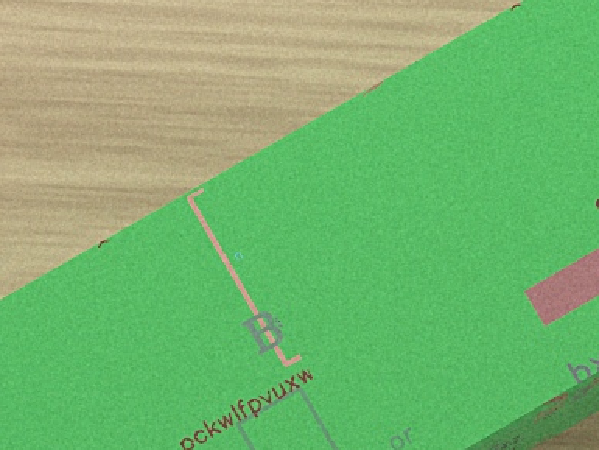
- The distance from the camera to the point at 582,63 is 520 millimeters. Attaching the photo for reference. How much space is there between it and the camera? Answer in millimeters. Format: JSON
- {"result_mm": 520}
